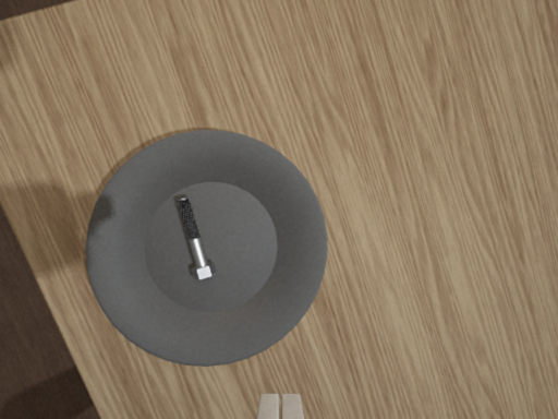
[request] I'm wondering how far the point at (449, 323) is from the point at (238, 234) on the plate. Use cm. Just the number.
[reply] 25.4
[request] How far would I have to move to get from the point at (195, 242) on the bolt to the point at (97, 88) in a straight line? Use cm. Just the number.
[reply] 15.8
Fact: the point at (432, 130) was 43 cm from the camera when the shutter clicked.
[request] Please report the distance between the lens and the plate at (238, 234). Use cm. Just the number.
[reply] 39.2
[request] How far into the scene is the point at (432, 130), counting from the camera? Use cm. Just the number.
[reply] 43
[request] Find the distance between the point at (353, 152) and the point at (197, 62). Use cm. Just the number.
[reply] 17.1
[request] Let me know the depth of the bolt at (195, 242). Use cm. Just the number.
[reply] 37
